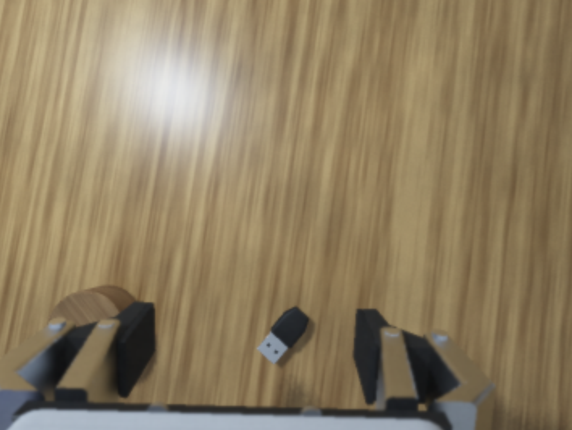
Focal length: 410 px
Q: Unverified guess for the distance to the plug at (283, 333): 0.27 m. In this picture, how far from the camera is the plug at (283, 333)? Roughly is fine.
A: 0.22 m
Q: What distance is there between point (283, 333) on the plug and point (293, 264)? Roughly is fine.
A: 0.04 m
